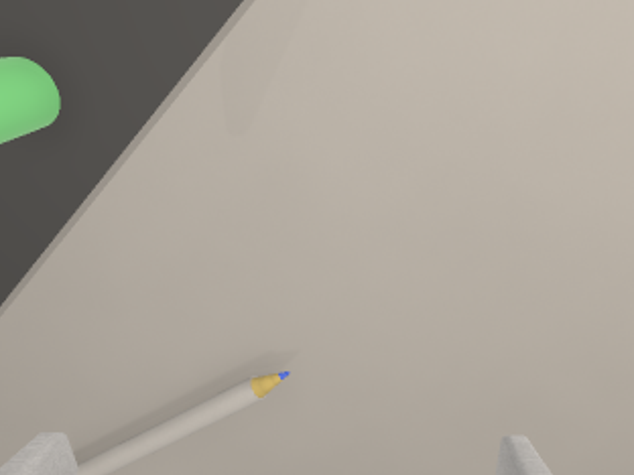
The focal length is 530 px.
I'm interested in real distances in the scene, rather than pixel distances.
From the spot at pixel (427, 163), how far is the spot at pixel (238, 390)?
8 cm or so.
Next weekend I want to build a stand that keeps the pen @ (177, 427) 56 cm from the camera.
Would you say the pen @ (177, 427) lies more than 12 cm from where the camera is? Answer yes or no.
Yes
